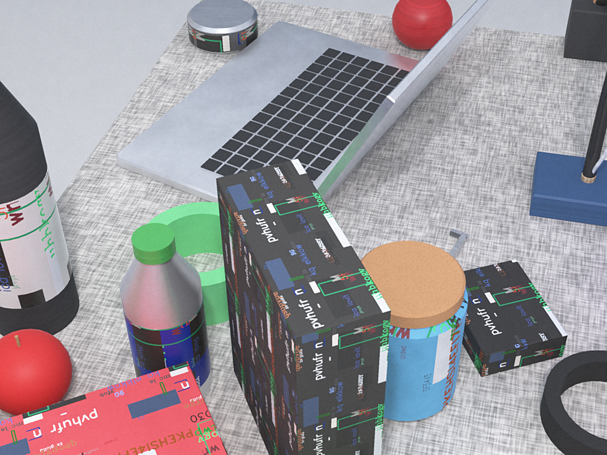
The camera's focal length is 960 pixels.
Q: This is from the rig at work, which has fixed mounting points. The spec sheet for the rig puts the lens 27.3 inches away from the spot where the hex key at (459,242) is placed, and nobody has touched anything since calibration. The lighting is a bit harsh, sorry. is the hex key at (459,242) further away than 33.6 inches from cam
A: Nope
